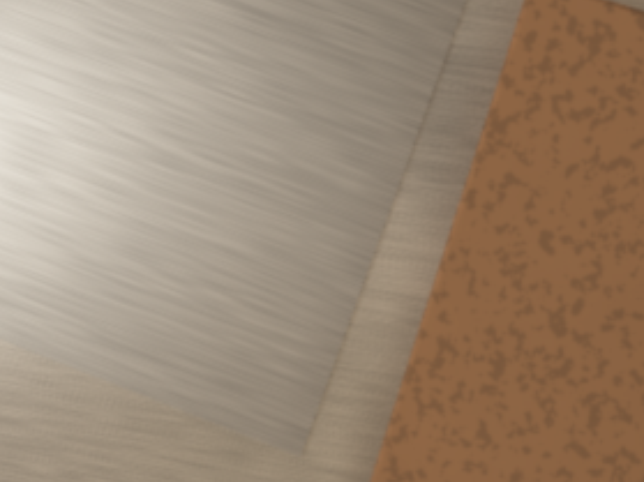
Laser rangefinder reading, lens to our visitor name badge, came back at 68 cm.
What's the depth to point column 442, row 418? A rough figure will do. 19 cm
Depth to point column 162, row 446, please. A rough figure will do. 30 cm
